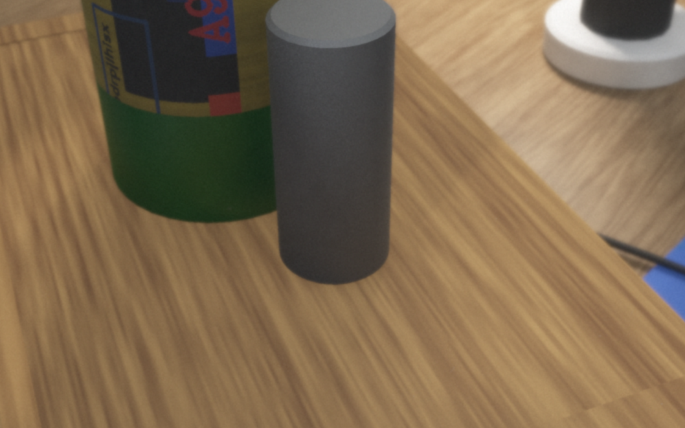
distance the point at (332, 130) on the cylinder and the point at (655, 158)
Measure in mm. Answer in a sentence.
Taking depth into account, the point at (332, 130) on the cylinder and the point at (655, 158) are 584 millimetres apart.
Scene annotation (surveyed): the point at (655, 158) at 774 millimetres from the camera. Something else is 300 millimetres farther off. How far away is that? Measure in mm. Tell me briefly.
That comes to 1074 millimetres.
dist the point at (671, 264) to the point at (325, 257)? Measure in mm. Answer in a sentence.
From the point at (671, 264) to the point at (325, 257) it is 448 millimetres.
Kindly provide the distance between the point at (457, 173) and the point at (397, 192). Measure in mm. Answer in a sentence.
The point at (457, 173) and the point at (397, 192) are 23 millimetres apart.
